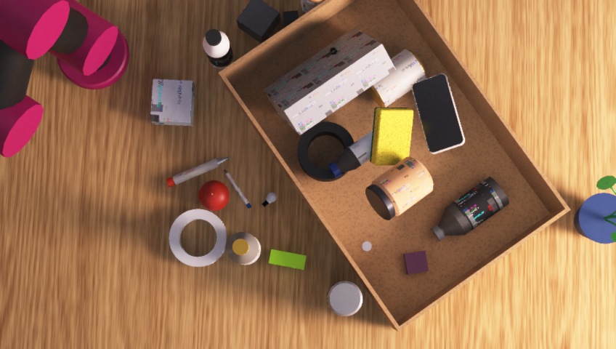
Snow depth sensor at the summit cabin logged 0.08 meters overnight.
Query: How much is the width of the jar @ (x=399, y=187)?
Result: 0.08 meters
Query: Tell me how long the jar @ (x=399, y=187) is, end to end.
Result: 0.12 meters
